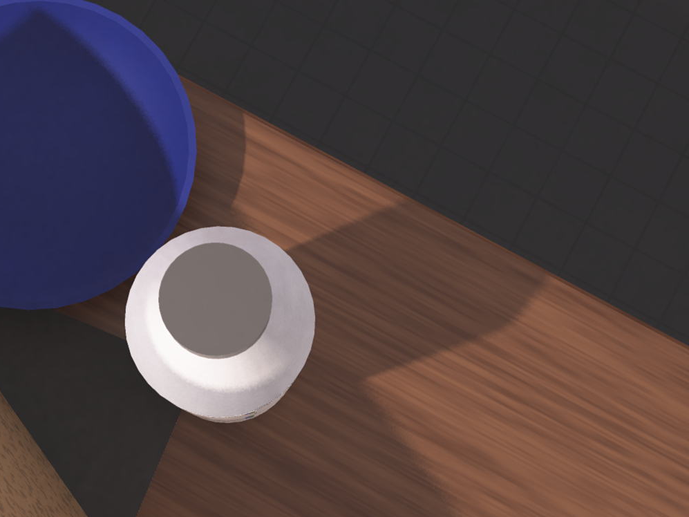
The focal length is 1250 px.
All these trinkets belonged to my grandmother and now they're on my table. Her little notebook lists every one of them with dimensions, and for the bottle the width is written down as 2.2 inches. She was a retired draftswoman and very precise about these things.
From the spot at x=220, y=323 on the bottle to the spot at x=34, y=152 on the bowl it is 8.5 inches.
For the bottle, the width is 2.2 inches.
